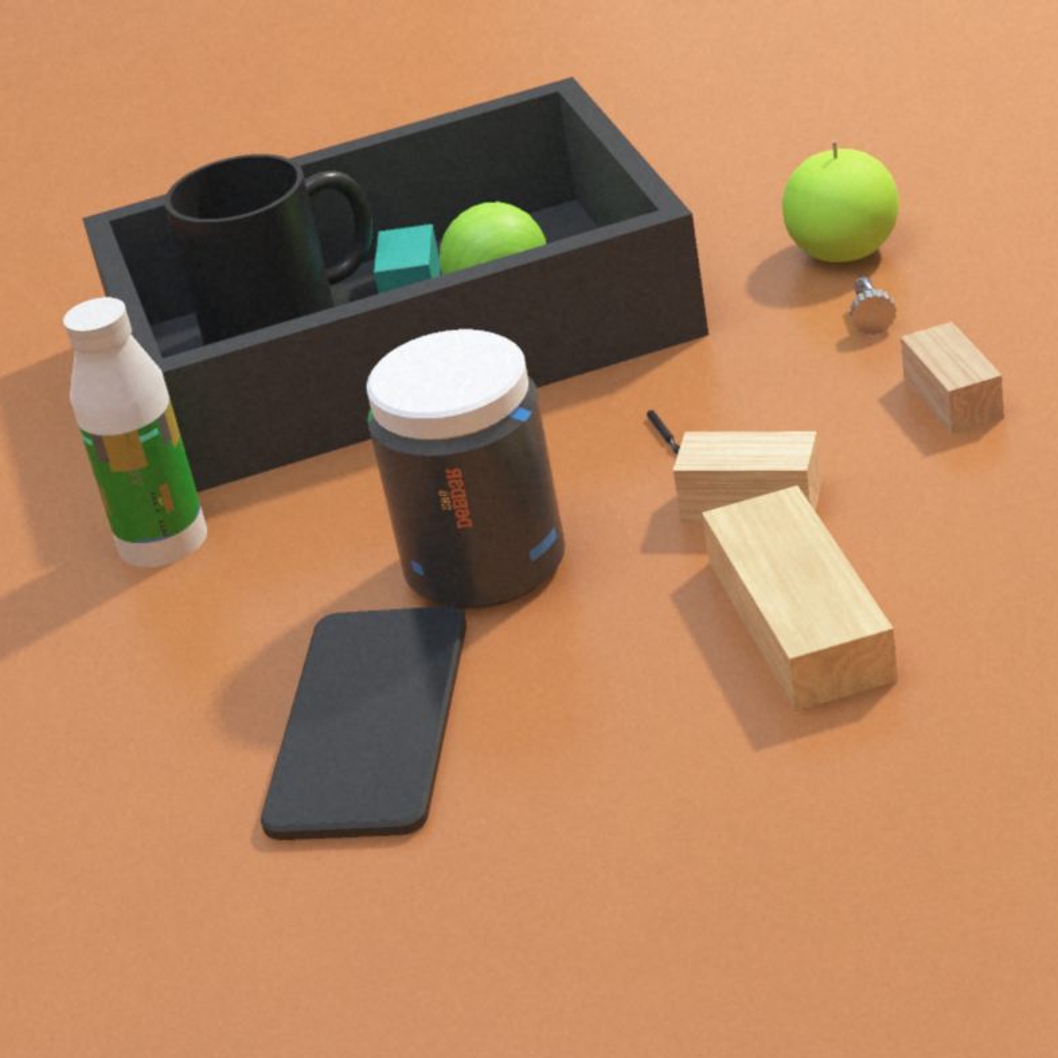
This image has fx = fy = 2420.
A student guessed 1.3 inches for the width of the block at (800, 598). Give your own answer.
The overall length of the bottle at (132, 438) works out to 5.5 inches.
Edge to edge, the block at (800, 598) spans 2.1 inches.
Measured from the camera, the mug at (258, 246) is 51.4 inches away.
